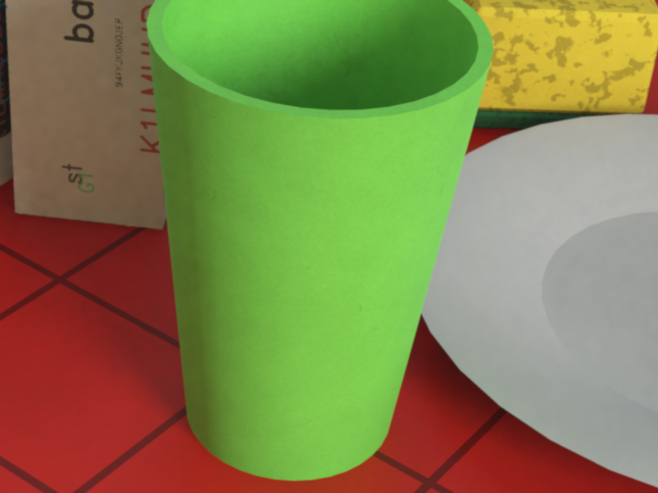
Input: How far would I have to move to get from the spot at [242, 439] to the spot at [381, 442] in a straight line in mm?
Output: 35
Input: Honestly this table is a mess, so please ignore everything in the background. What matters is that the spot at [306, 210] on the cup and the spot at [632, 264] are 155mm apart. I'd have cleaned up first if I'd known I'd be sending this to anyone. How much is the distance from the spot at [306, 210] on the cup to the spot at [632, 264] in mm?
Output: 155
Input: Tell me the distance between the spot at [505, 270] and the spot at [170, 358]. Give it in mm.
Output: 93
